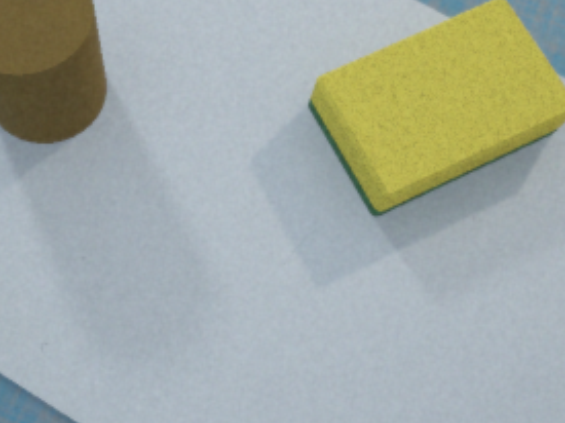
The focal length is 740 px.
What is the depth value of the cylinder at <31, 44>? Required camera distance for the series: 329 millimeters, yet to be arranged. 279 millimeters
